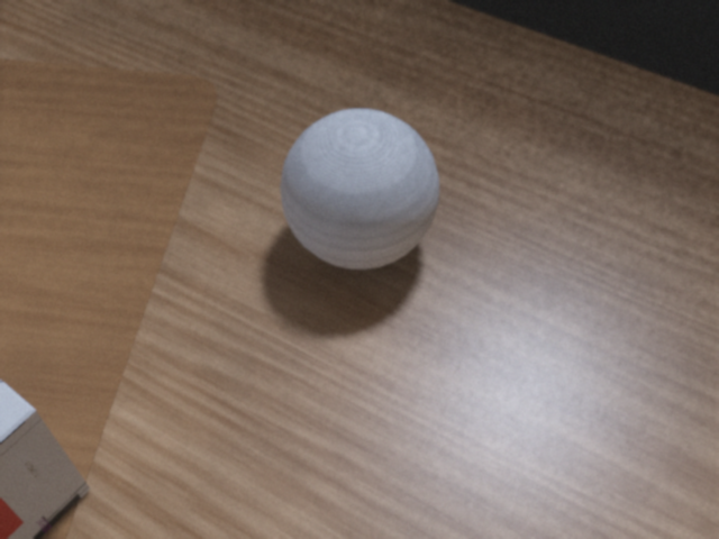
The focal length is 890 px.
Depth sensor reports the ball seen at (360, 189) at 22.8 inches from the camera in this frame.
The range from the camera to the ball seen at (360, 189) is 22.8 inches.
